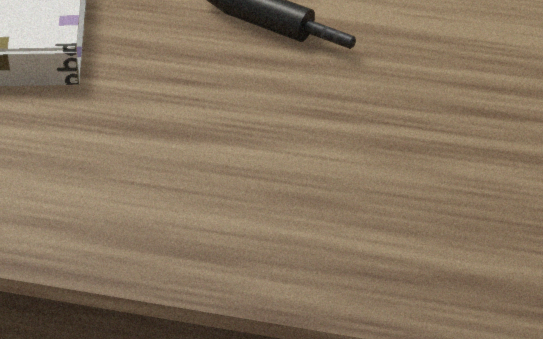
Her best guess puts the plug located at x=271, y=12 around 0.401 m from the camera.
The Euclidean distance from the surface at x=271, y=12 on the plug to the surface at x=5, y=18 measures 0.068 m.
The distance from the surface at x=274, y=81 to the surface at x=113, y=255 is 0.071 m.
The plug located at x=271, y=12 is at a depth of 0.334 m.
